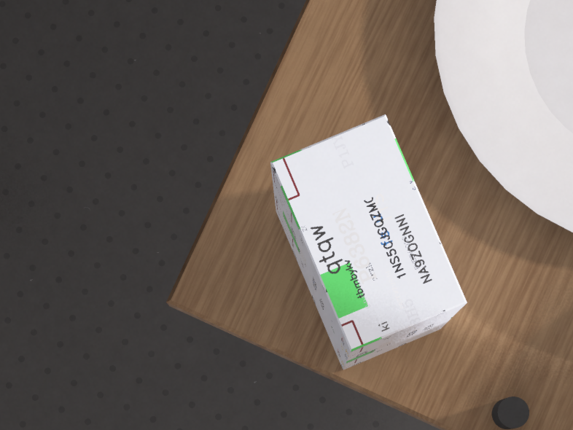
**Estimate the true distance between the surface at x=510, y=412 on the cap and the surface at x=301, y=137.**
18 cm

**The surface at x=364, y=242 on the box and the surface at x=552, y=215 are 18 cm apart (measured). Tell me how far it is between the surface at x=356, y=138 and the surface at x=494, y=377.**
21 cm

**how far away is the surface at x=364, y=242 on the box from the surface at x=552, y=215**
18 cm

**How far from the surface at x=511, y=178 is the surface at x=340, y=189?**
17 cm

